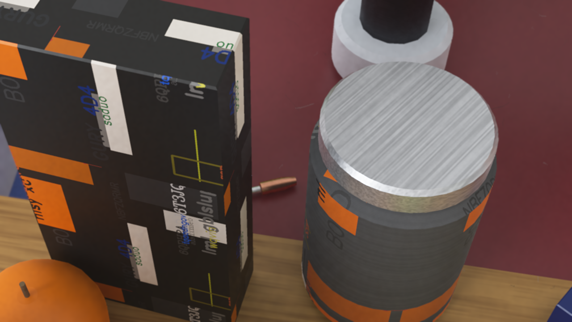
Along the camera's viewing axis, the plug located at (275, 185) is 472 mm out.
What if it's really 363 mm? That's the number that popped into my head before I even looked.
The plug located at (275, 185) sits 472 mm from the camera.
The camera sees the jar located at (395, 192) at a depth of 326 mm.
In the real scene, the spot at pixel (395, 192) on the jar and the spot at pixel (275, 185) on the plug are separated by 153 mm, point to point.
